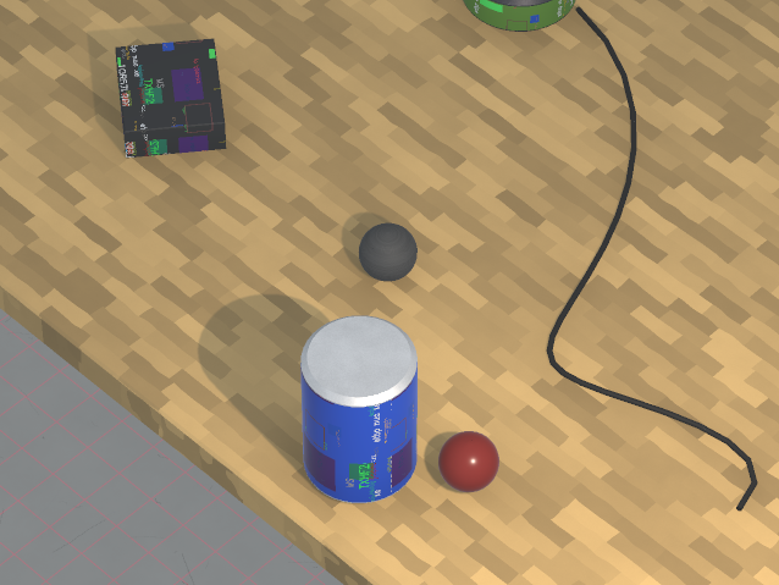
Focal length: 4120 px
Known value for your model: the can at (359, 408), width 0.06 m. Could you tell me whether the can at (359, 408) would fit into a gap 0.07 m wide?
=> Yep
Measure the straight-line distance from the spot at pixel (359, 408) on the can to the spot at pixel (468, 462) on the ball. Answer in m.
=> Approx. 0.08 m
